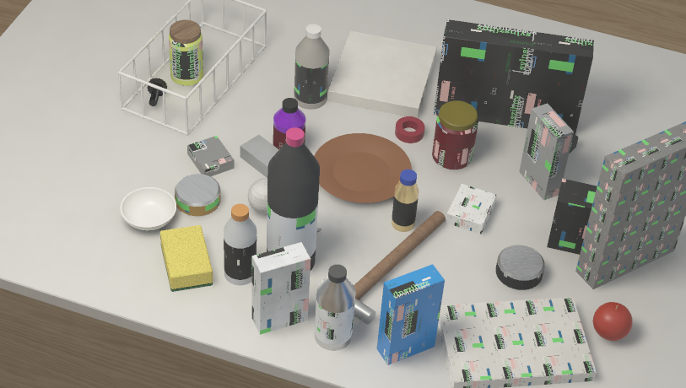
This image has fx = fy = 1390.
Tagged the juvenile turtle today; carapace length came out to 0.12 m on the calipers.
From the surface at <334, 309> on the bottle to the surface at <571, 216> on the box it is 0.49 m.
